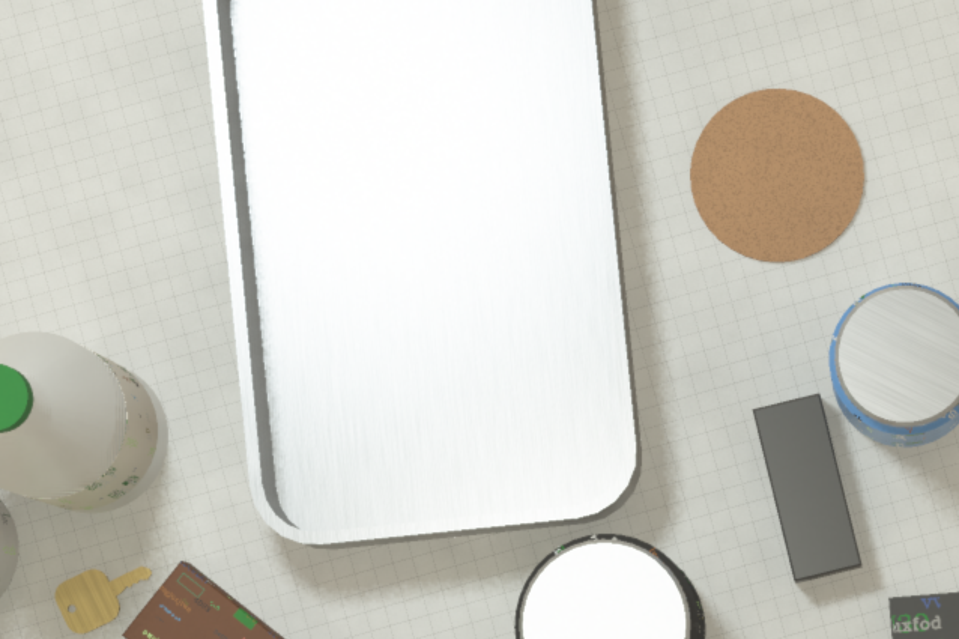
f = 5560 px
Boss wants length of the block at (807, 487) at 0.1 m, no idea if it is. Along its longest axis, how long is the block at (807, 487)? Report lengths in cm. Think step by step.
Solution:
Depth ≈ 272.6 cm
Endpoints: (786, 402), (828, 574)
Size in the image = √((828 - 786)² + (574 - 402)²) = 177 px
Actual size = depth × size in the image / focal length = 272.6 × 177 / 5560 = 8.7 cm
